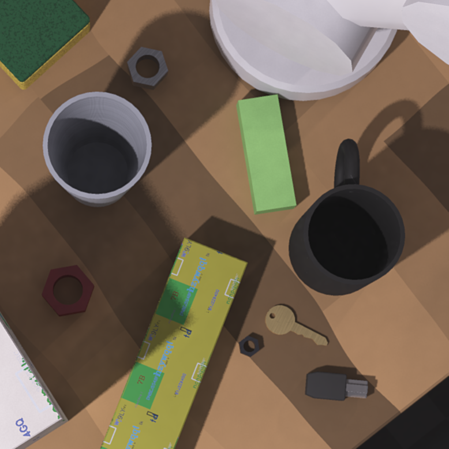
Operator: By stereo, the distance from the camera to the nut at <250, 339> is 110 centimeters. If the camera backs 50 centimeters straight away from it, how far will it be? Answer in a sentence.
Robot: It works out to 160 centimeters.
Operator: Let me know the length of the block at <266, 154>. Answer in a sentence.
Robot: It's 7.9 centimeters long.
